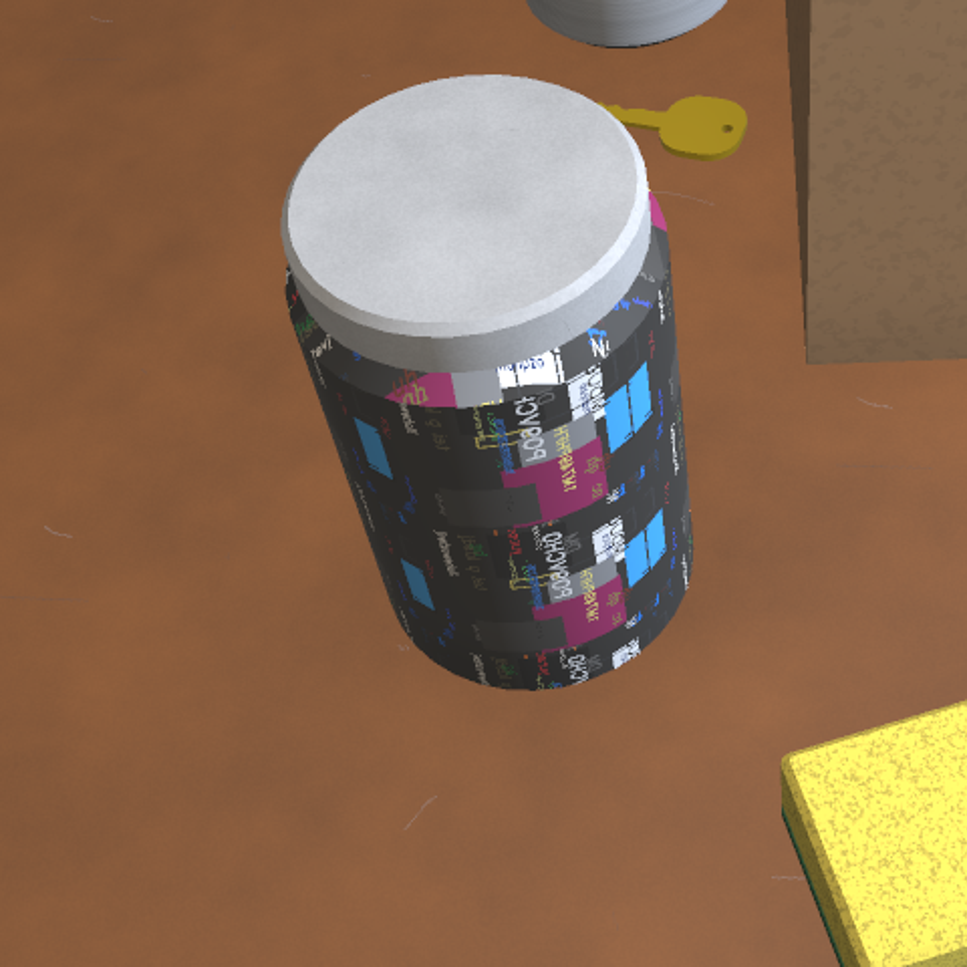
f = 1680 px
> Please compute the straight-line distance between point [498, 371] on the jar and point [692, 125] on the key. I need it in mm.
250 millimeters
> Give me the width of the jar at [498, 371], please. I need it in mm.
81 millimeters
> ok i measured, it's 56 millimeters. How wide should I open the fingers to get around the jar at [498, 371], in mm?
56 millimeters
